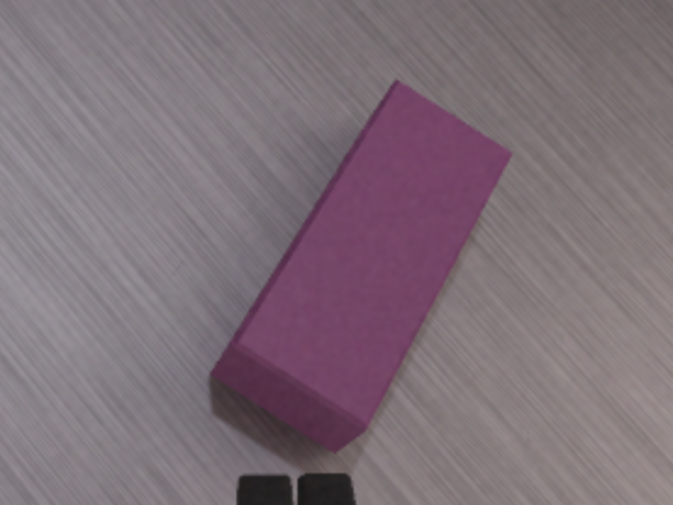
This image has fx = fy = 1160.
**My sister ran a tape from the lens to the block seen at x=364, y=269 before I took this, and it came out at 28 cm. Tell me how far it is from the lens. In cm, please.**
28

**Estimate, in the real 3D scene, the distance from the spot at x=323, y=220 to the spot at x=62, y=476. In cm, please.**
8.6

